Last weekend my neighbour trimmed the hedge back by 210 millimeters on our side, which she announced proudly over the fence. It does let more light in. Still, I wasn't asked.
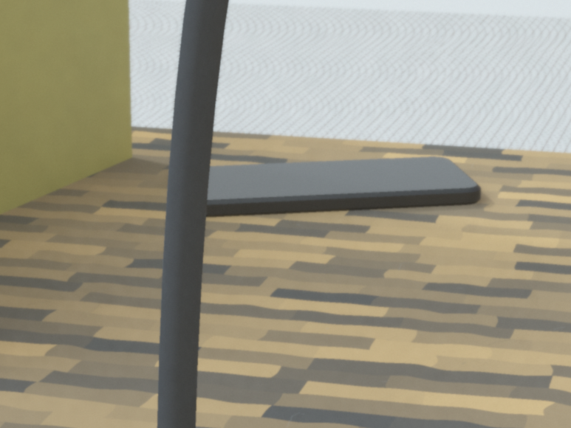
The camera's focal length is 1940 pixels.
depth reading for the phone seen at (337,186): 916 millimeters
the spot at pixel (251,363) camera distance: 702 millimeters
